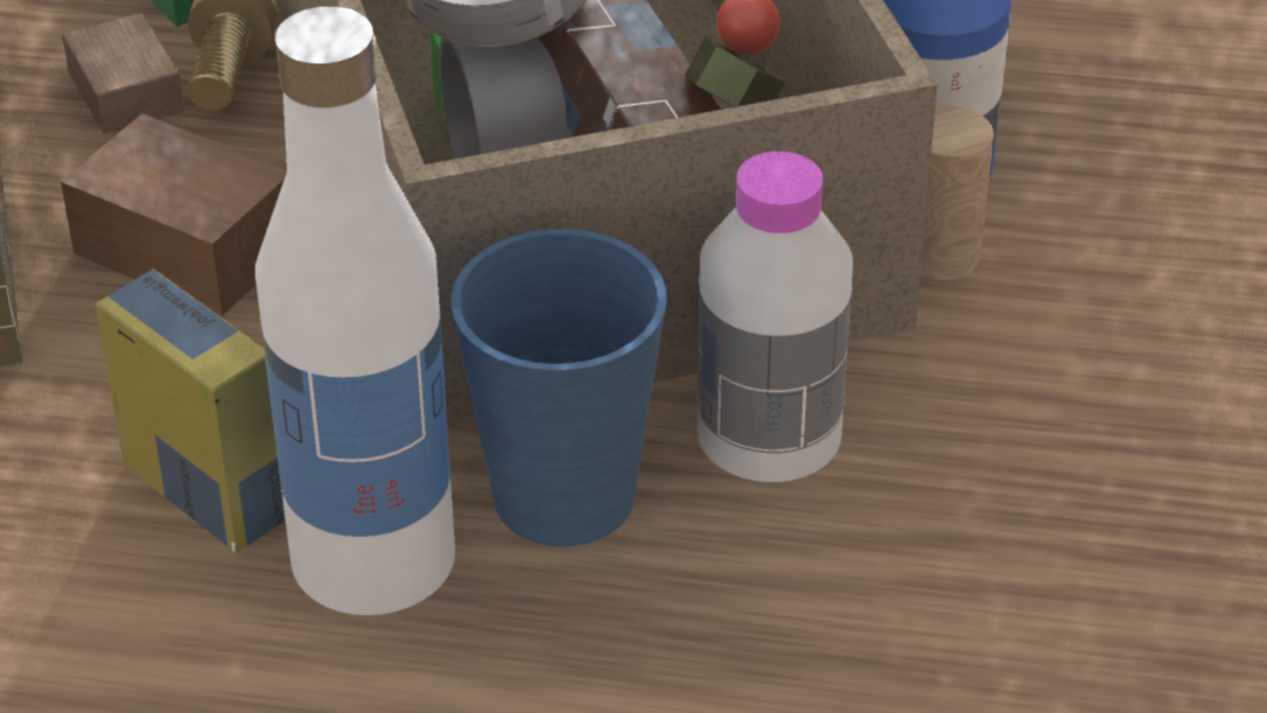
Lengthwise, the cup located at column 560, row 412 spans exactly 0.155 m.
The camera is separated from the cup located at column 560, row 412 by 1.264 m.
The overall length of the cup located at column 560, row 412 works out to 0.155 m.
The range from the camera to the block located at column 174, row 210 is 1.468 m.
